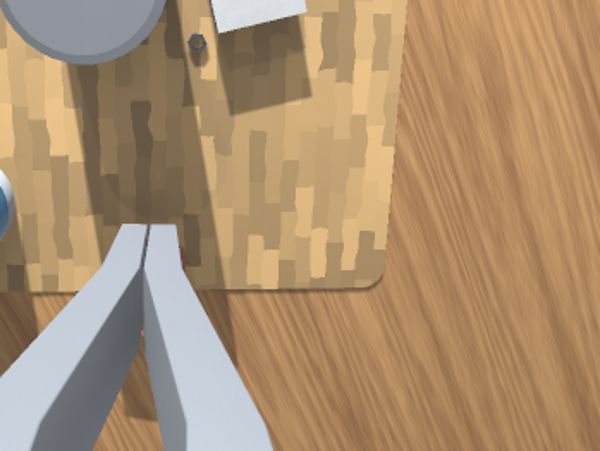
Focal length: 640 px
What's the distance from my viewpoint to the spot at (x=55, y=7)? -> 223 millimetres
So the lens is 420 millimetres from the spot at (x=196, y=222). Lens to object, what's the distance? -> 420 millimetres
